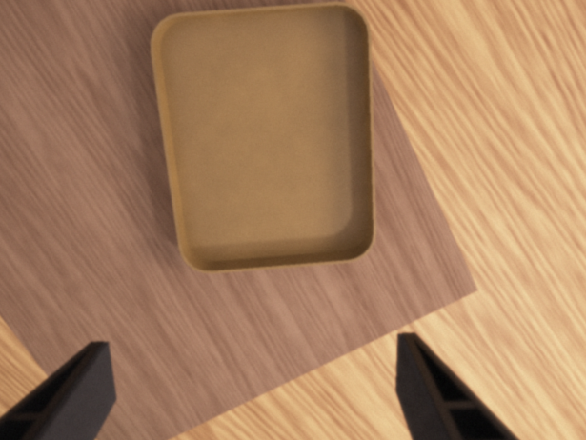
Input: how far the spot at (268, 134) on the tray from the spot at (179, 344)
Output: Roughly 0.211m in a straight line.
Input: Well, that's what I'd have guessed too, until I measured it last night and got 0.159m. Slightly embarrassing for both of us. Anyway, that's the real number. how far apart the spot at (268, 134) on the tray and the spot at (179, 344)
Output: Straight line: 0.159m.
